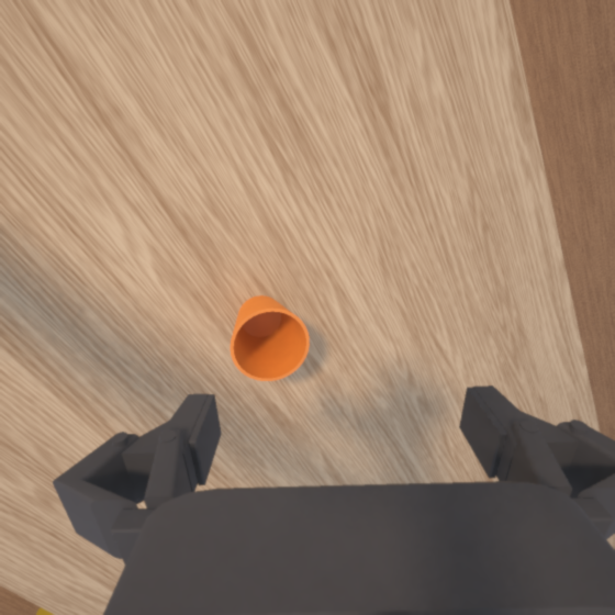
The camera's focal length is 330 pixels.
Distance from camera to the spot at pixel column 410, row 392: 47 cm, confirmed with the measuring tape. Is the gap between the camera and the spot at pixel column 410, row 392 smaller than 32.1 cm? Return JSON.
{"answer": false}
